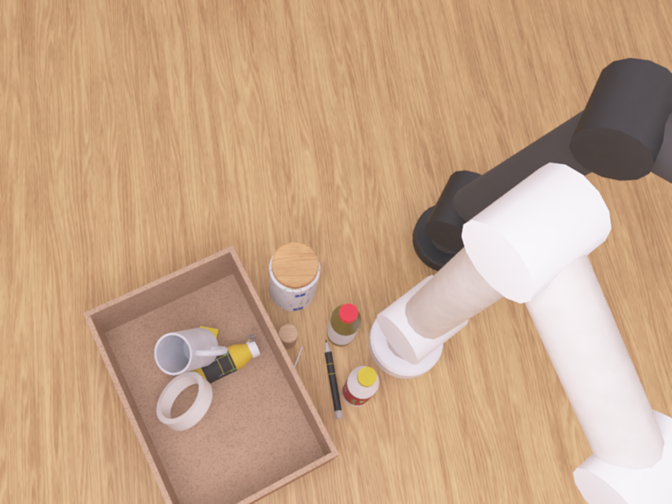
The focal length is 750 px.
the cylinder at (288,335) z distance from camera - 1275 mm
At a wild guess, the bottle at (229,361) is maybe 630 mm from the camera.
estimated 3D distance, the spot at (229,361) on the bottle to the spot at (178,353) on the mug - 85 mm
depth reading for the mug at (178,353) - 1239 mm
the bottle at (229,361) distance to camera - 1259 mm
